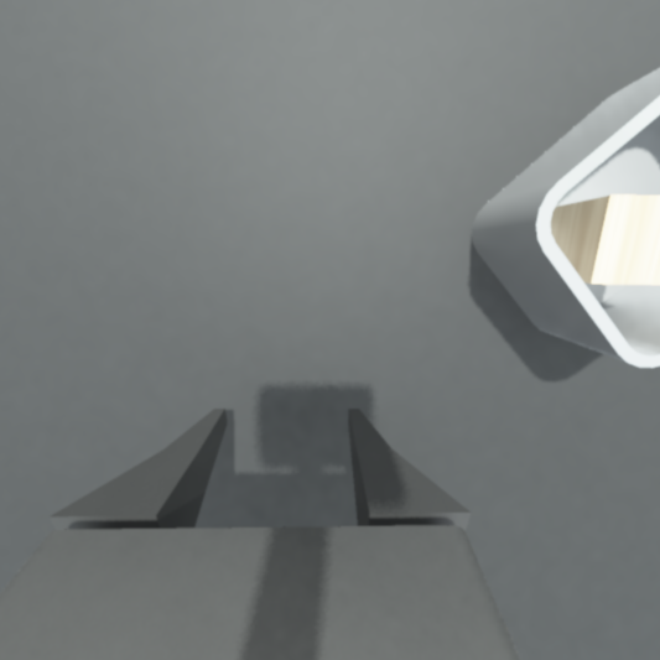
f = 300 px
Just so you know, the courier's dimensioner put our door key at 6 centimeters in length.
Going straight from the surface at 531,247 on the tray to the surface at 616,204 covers 4 centimeters.
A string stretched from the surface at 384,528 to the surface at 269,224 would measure 13 centimeters.
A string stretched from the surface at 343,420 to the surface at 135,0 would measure 22 centimeters.
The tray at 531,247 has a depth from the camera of 11 centimeters.
